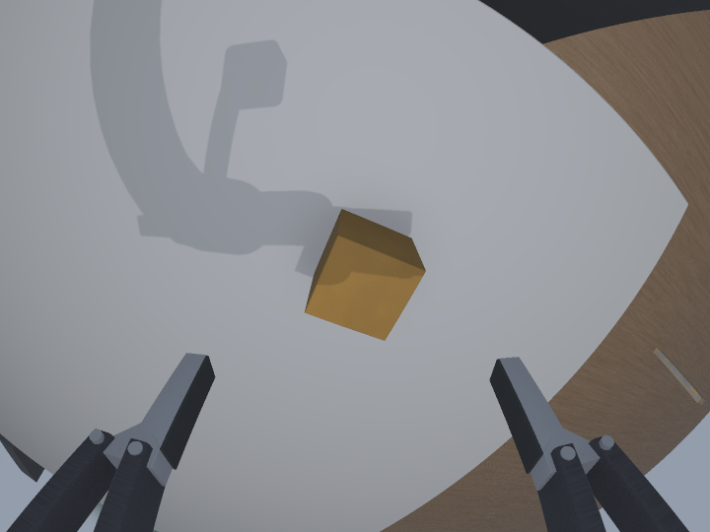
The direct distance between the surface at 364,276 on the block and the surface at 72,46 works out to 29.3 centimeters.
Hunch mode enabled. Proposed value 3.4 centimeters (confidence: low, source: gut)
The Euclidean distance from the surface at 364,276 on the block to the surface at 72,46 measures 29.3 centimeters.
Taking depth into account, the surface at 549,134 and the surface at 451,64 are 8.4 centimeters apart.
